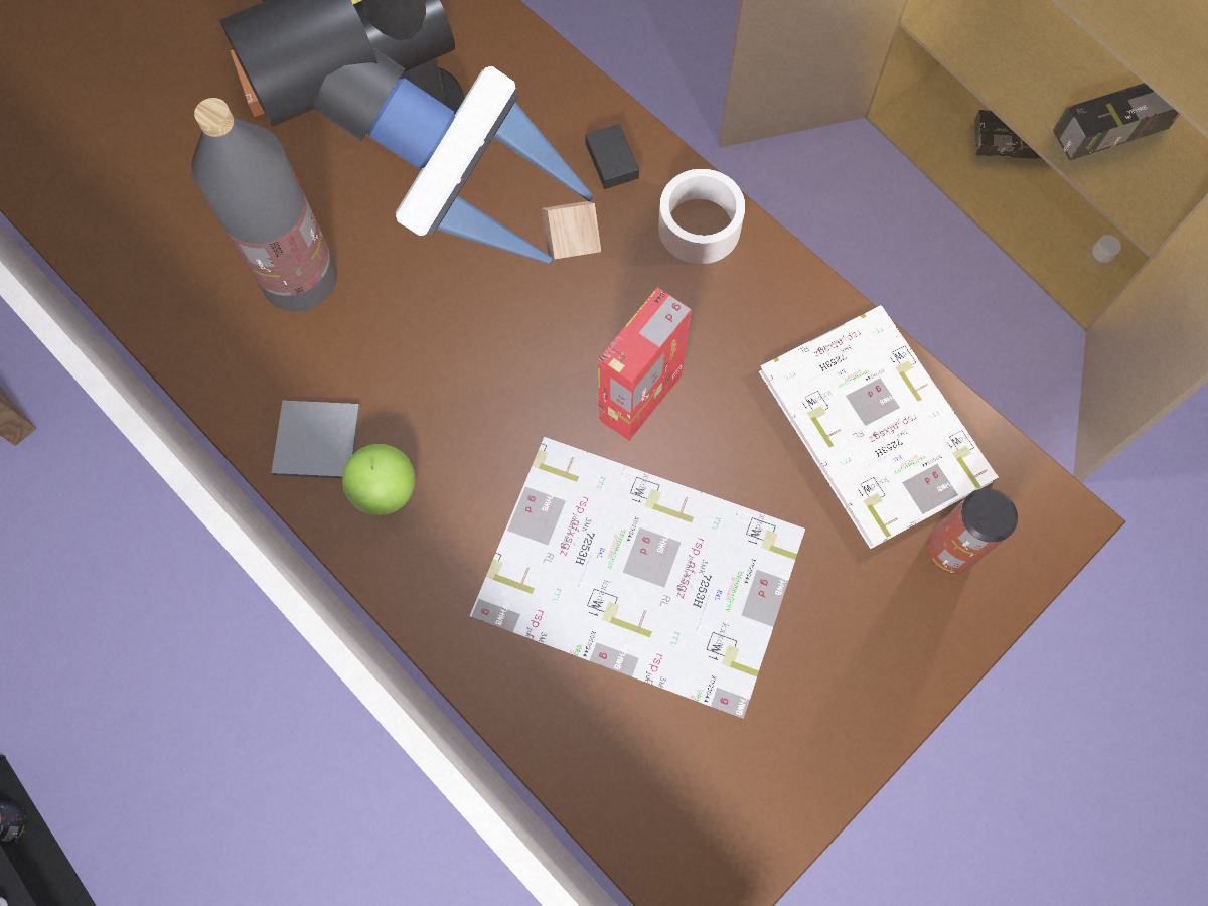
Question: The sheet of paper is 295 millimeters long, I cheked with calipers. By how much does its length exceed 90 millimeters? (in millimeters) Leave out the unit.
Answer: 205

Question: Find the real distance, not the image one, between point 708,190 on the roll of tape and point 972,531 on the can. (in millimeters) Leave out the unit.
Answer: 505

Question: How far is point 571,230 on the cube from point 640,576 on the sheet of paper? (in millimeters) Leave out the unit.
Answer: 425

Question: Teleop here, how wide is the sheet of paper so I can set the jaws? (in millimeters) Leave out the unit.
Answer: 208

